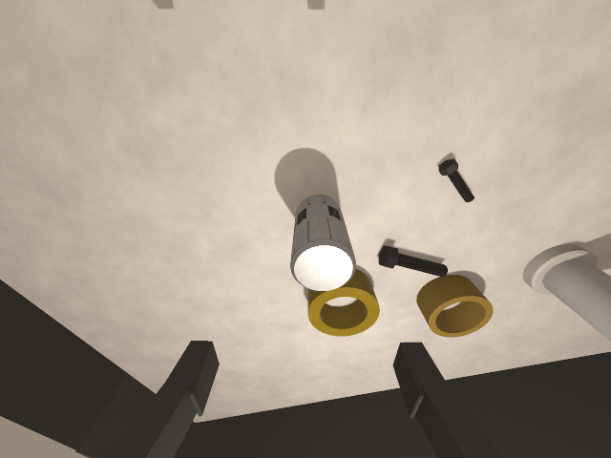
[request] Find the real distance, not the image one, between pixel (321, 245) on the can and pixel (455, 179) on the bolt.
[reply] roughly 208 mm
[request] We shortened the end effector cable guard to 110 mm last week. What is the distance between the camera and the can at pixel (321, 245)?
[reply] roughly 213 mm
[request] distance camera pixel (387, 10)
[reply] roughly 222 mm
